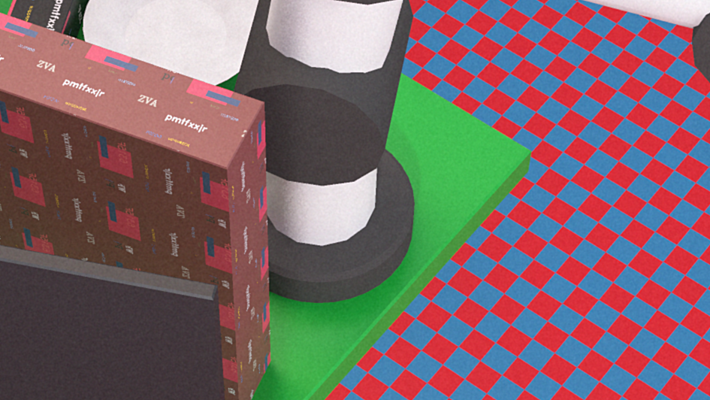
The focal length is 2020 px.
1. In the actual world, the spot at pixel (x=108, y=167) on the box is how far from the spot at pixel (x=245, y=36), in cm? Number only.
39.2
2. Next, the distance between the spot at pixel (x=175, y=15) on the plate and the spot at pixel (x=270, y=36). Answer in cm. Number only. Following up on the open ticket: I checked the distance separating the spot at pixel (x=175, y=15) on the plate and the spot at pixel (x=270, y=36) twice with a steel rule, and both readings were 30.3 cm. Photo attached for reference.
30.3
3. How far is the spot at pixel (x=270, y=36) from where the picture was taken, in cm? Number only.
121.1
